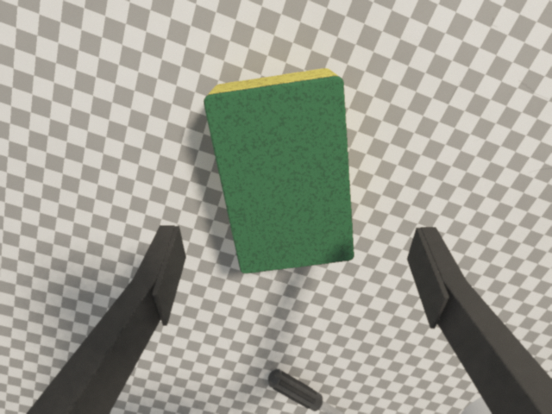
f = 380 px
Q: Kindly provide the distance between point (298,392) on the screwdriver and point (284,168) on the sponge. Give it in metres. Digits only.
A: 0.194
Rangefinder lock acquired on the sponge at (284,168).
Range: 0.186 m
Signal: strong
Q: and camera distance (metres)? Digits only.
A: 0.186
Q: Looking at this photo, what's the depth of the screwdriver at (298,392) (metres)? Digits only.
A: 0.293
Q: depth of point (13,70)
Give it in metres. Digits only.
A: 0.203
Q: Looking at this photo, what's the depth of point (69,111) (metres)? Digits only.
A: 0.212
